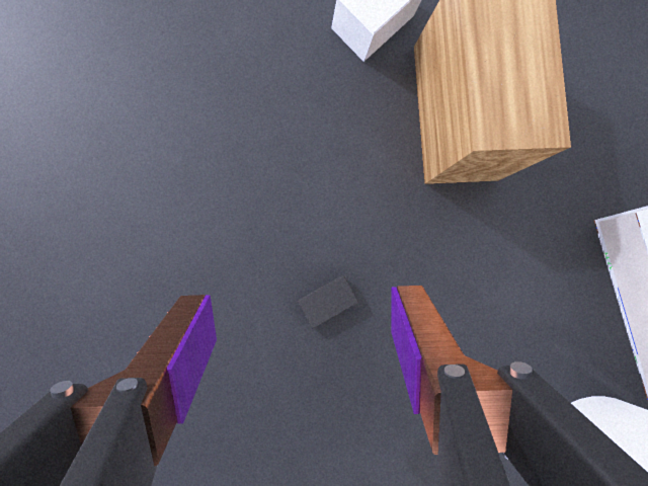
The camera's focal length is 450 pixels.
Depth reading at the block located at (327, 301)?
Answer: 252 mm
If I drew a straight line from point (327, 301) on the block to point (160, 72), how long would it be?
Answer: 165 mm
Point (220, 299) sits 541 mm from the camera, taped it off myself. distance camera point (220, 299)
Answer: 541 mm
